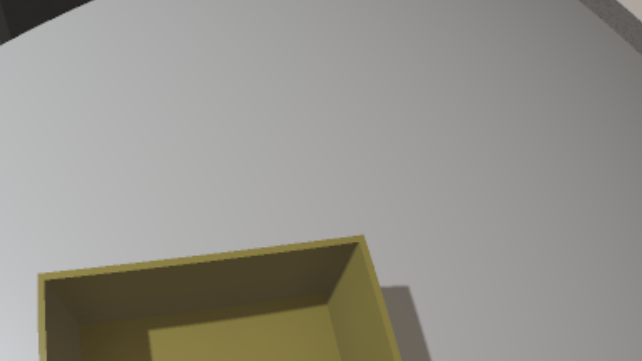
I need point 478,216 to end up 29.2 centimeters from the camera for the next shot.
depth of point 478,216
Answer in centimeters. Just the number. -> 43.4
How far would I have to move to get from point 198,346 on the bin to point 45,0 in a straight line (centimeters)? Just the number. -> 124.2
